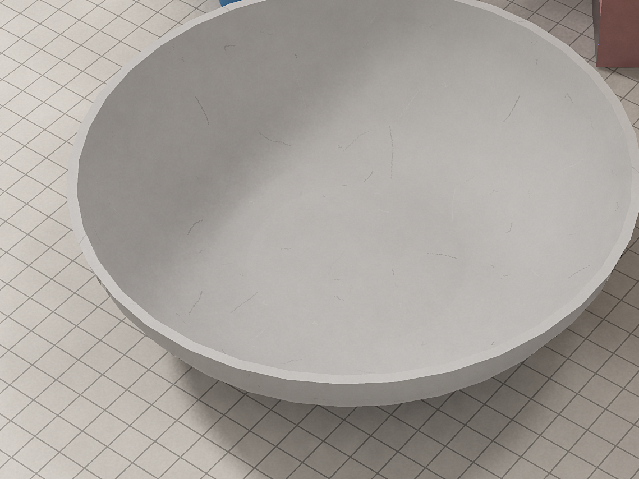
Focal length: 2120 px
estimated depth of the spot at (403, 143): 663 millimeters
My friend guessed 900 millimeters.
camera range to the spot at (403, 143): 663 millimeters
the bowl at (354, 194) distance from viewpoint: 653 millimeters
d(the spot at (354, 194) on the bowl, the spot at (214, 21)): 69 millimeters
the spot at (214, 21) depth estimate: 652 millimeters
